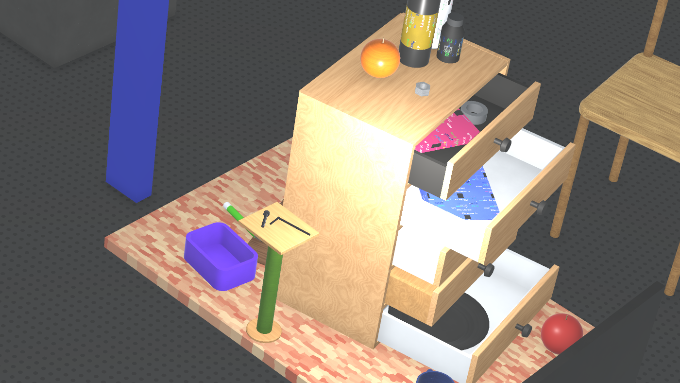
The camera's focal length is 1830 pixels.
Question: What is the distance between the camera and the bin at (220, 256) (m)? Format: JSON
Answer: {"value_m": 3.6}

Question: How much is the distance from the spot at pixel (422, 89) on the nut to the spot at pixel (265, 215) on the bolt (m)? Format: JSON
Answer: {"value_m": 0.4}

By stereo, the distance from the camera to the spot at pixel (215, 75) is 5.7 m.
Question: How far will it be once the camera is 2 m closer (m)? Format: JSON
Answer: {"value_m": 3.7}

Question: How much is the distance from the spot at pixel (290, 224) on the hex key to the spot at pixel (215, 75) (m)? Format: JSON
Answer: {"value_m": 2.5}

